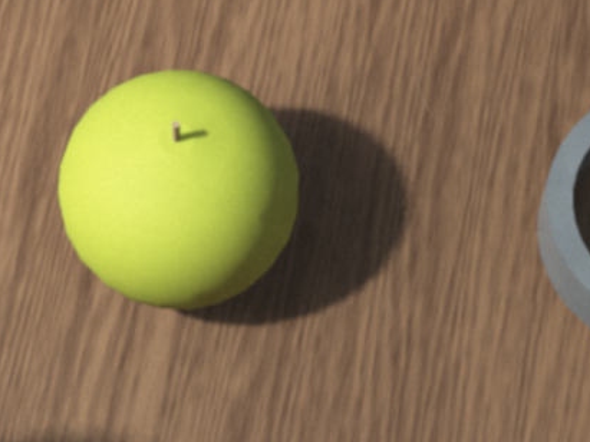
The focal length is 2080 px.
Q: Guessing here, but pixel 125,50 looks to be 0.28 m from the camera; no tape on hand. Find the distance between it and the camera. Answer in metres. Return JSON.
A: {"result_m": 0.763}
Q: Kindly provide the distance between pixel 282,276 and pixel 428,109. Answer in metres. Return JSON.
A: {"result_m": 0.085}
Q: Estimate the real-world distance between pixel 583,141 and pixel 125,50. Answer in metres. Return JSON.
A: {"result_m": 0.17}
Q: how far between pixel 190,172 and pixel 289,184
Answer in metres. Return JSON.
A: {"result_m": 0.038}
